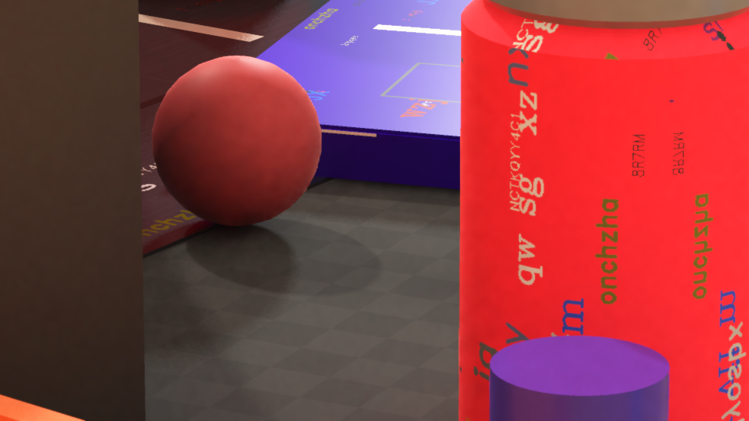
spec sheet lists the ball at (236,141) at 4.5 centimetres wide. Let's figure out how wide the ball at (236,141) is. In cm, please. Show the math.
Physical size: about 4.5 cm (your figure)
Answer: 4.5 cm
